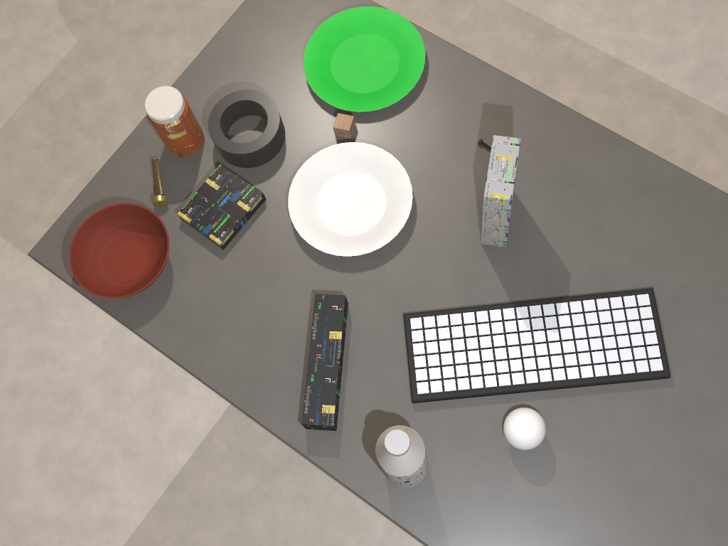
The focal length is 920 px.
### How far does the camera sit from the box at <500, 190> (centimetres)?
121.1 cm

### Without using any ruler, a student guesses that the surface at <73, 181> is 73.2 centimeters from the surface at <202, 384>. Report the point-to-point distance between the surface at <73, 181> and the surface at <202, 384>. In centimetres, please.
68.1 cm

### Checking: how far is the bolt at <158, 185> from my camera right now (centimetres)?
143.8 cm

